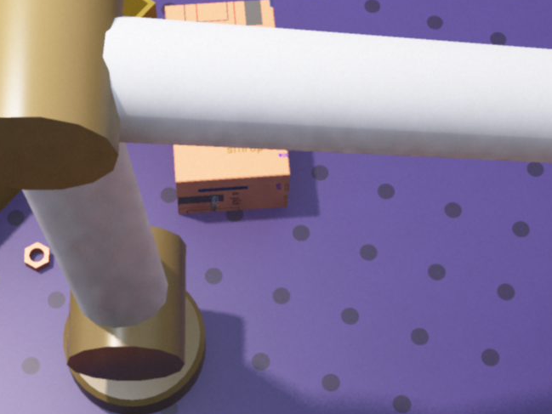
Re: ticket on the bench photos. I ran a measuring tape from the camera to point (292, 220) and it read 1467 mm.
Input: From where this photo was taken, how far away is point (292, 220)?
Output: According to the information above, 1467 mm.
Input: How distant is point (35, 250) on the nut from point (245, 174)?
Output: It comes to 237 mm.
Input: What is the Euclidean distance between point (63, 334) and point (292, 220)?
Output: I get 266 mm.
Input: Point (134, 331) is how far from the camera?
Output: Depth: 1215 mm.
